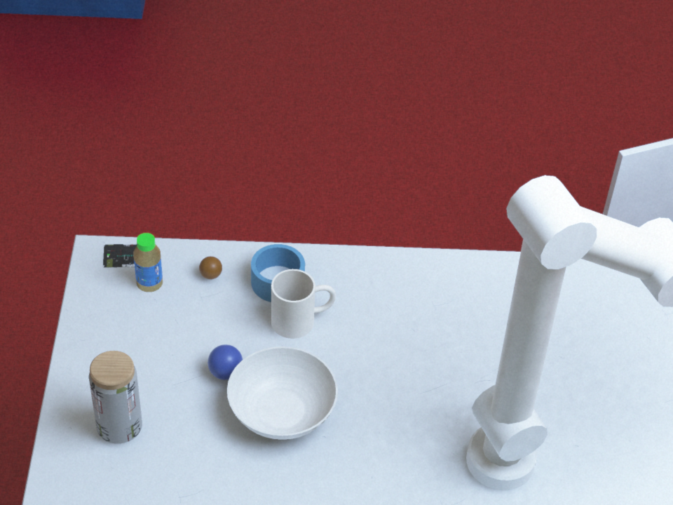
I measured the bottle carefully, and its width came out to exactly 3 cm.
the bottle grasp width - 3 cm
